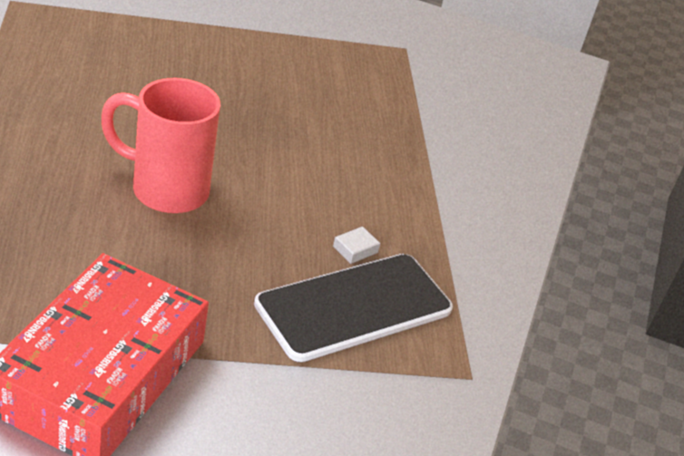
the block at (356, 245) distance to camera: 91.5 cm
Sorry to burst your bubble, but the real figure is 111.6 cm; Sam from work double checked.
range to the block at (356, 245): 111.6 cm
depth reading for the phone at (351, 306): 105.2 cm
